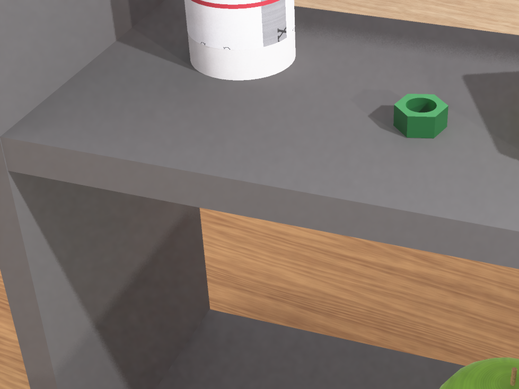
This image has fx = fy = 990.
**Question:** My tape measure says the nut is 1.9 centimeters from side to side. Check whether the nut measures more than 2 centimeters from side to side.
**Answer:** no

